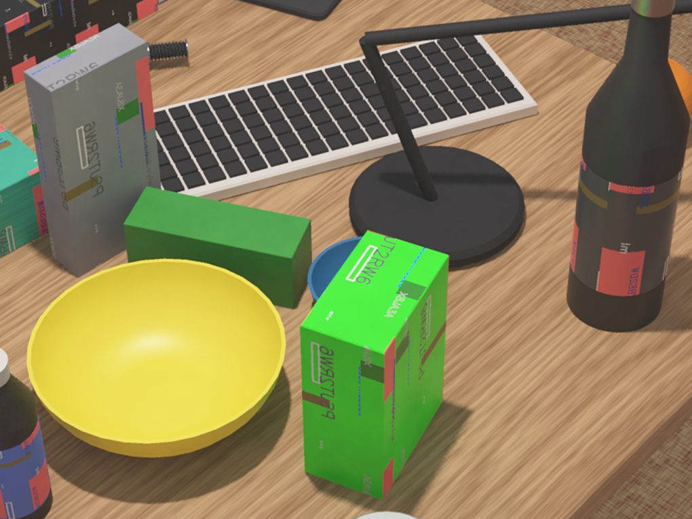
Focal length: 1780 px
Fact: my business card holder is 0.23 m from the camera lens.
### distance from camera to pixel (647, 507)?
Approx. 2.06 m.

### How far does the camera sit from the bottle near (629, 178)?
Approx. 1.3 m.

